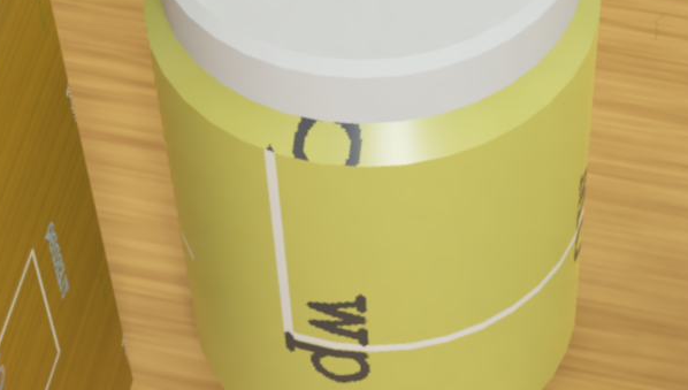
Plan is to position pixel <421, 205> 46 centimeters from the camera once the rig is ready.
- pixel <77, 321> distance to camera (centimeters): 38
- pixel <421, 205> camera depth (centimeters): 34
